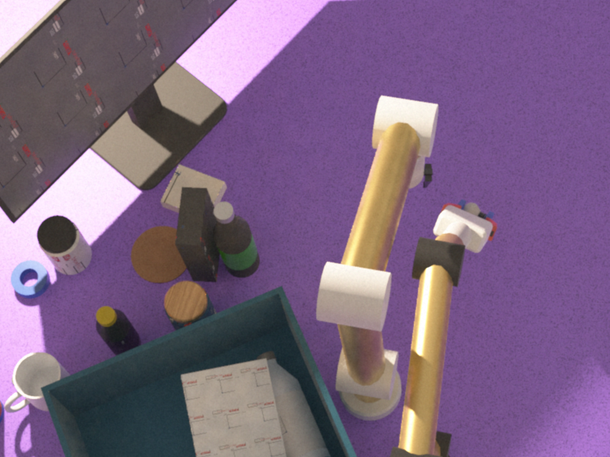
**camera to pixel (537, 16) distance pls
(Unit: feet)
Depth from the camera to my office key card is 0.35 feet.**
8.2

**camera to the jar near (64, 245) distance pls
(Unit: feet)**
7.5

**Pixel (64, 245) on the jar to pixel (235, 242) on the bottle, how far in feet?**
0.9

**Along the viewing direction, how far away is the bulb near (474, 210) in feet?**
7.4

